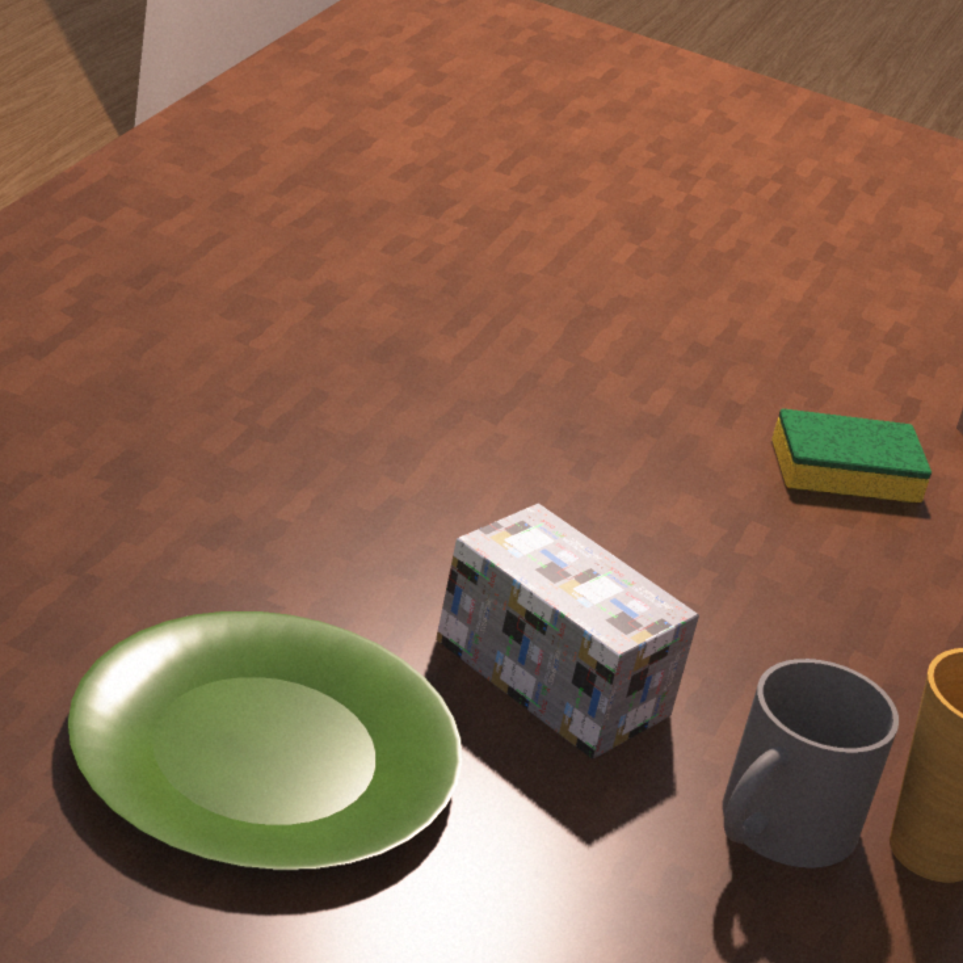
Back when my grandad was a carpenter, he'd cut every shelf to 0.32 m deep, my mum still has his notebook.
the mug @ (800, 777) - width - 0.073 m
